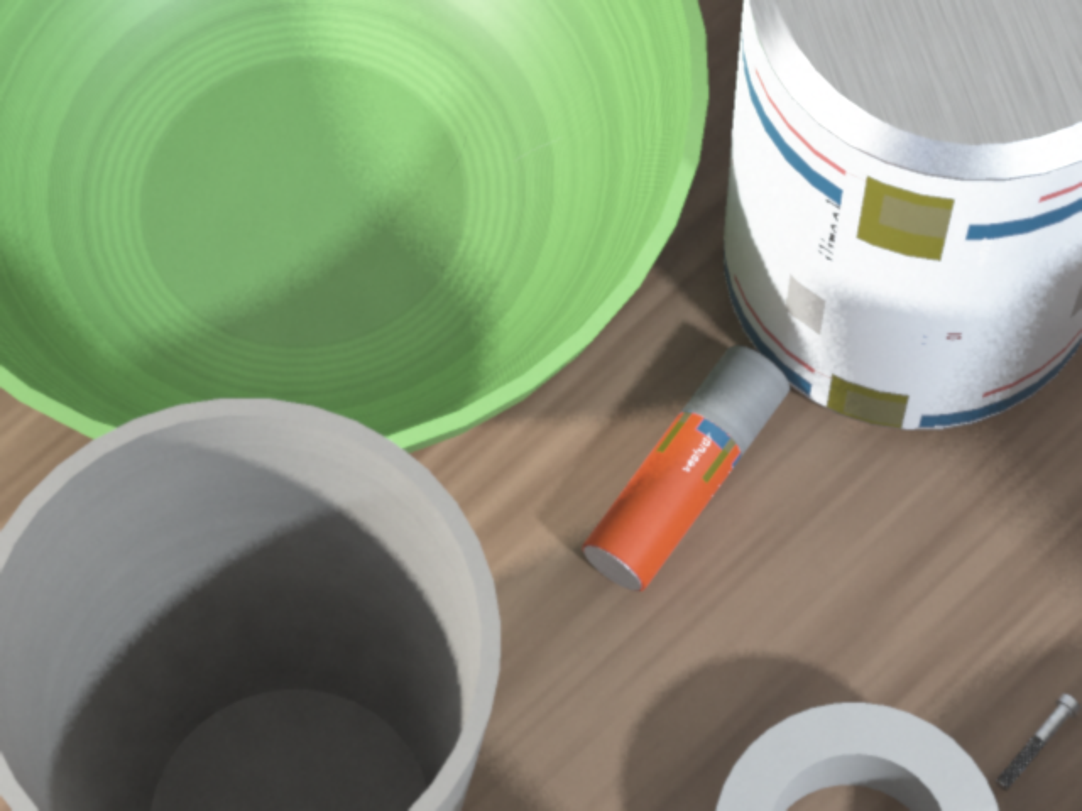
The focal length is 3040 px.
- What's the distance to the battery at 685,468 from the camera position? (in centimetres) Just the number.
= 56.9
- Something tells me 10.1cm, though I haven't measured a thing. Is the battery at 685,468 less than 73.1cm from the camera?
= yes
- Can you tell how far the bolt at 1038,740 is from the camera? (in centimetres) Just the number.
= 55.7
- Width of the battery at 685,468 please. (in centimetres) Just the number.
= 1.4
